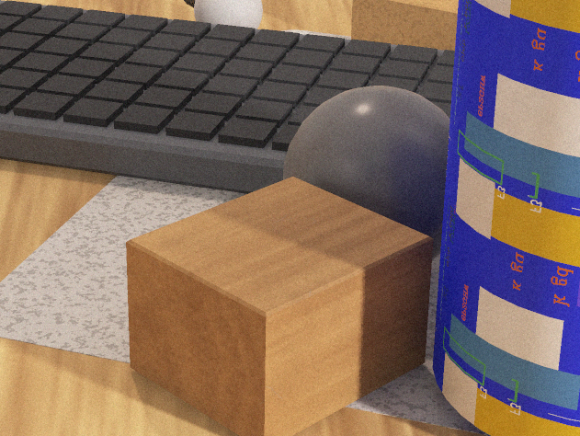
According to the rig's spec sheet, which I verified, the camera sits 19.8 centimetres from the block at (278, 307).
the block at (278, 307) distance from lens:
19.8 centimetres
